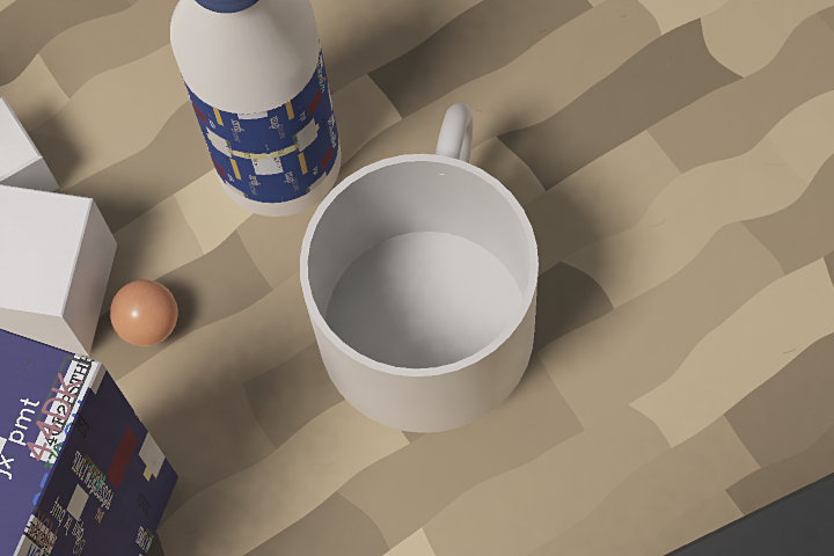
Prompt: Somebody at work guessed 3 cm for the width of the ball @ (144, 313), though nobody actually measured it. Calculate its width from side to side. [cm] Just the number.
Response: 2.6

